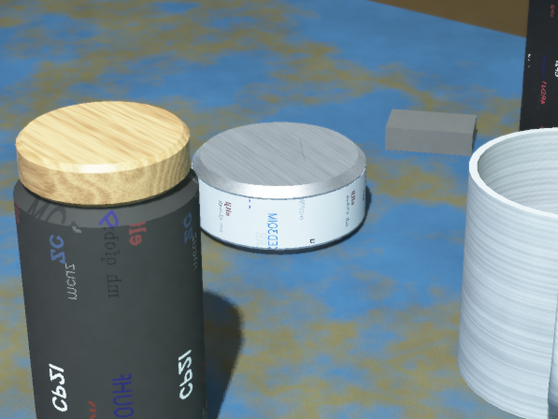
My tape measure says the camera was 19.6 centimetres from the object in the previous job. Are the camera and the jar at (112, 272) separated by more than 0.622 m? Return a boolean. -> false
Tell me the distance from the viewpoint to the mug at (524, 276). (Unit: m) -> 0.499 m
